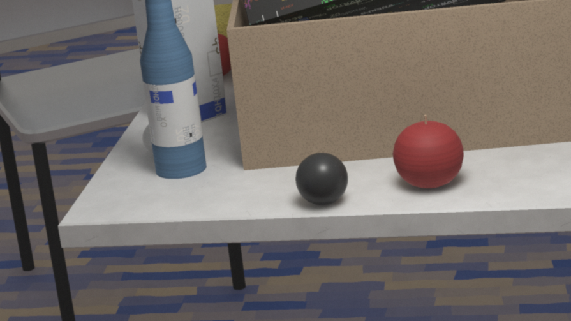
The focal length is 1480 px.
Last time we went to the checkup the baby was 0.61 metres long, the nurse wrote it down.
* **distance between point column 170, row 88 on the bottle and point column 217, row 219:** 0.18 metres
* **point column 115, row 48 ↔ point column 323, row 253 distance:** 1.95 metres
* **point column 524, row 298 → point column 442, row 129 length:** 1.53 metres
